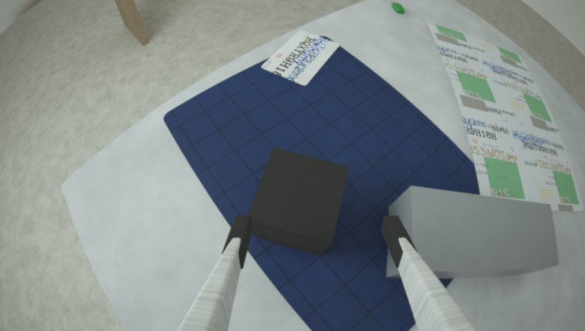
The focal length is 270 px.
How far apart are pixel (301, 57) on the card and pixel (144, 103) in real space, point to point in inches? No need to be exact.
41 inches

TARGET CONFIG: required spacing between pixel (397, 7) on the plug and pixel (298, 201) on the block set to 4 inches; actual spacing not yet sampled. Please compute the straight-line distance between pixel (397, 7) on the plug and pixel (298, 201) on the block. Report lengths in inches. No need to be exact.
14 inches

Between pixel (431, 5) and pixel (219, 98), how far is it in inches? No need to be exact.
16 inches

